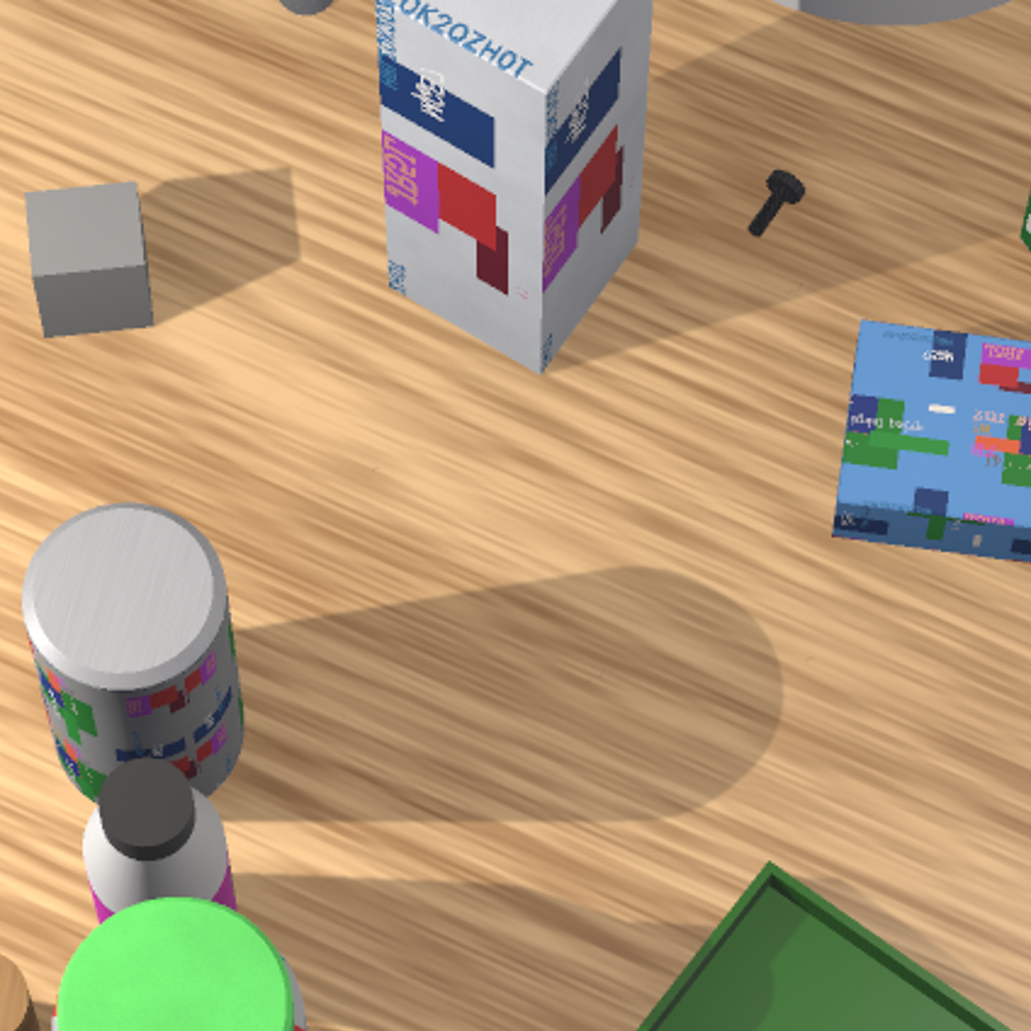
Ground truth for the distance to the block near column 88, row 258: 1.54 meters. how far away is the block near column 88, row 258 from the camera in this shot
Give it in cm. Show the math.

Depth = 154.0 cm, as given
No estimate is needed, so the answer is 154.0 cm.
